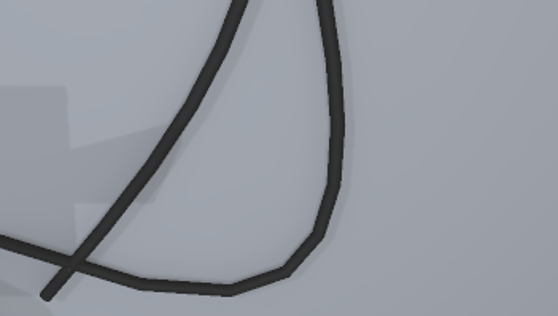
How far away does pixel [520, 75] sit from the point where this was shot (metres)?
0.278 m.

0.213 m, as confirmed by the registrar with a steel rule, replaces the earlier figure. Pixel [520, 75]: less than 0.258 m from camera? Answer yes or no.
Yes.

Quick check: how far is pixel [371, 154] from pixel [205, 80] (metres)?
0.056 m.

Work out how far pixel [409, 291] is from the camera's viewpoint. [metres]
0.236 m.

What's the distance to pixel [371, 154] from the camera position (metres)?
0.214 m.

